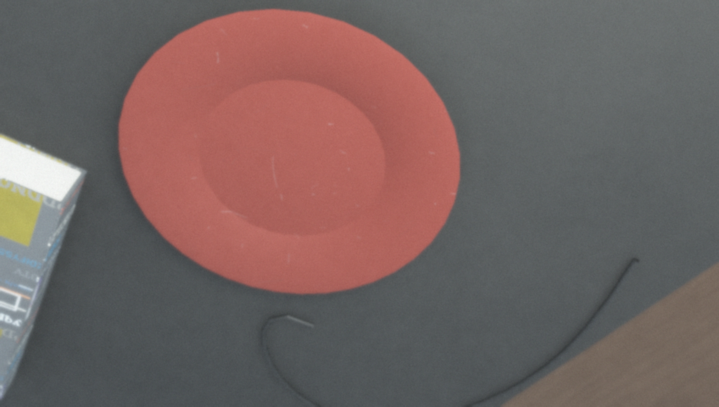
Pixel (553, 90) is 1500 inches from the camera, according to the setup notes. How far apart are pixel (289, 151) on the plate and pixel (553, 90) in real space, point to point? approx. 5.4 inches
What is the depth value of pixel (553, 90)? 1500 inches can't be right. It looks like about 11.7 inches.
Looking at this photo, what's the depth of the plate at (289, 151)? approx. 12.6 inches
